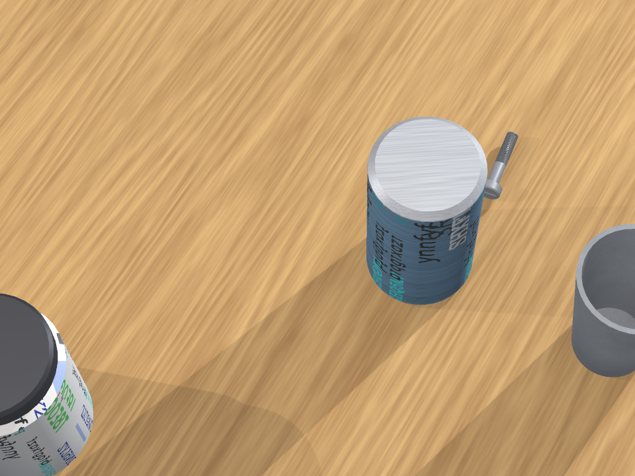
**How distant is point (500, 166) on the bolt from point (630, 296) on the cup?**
Around 12 centimetres.

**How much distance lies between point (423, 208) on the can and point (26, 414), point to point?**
They're about 23.7 centimetres apart.

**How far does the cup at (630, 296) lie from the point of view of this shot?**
It's about 83.4 centimetres away.

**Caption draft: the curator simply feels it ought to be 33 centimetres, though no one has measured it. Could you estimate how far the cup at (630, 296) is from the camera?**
Approximately 83.4 centimetres.

